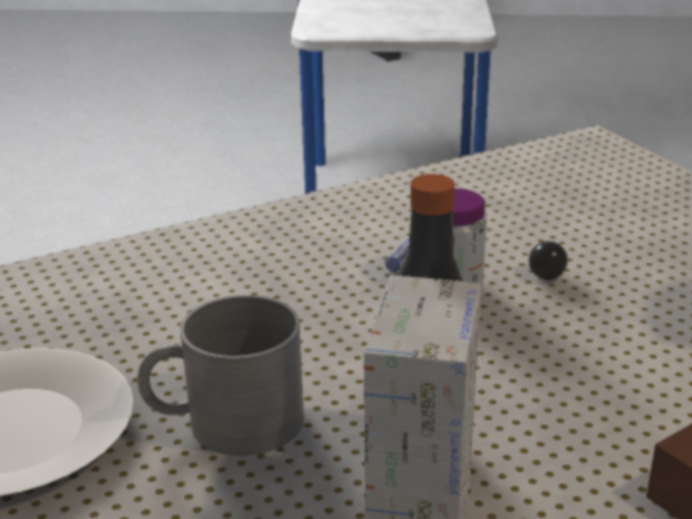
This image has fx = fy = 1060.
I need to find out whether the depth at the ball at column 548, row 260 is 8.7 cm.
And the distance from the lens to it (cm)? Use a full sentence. In camera coordinates, the ball at column 548, row 260 has a depth of 104.3 cm.
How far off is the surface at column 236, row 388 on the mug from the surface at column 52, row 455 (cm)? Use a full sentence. As the crow flies, the surface at column 236, row 388 on the mug to the surface at column 52, row 455 is 15.8 cm.
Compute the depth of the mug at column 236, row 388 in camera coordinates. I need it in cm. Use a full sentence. The camera sees the mug at column 236, row 388 at a depth of 80.1 cm.
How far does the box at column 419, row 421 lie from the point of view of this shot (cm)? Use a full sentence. The depth at the box at column 419, row 421 is 65.8 cm.
